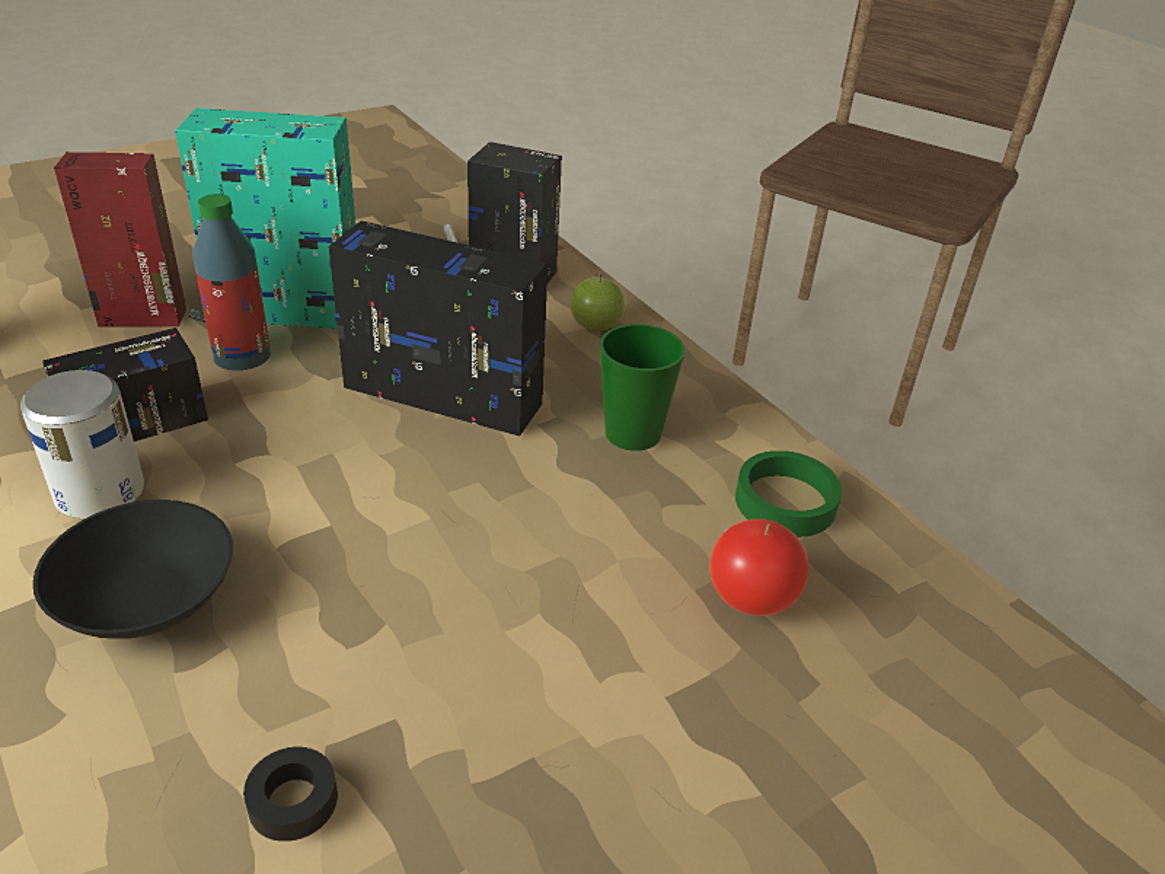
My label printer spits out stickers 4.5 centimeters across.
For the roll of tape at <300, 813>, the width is 5.6 centimeters.
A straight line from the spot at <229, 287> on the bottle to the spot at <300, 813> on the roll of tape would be 54.9 centimeters long.
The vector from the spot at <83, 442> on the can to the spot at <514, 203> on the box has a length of 53.8 centimeters.
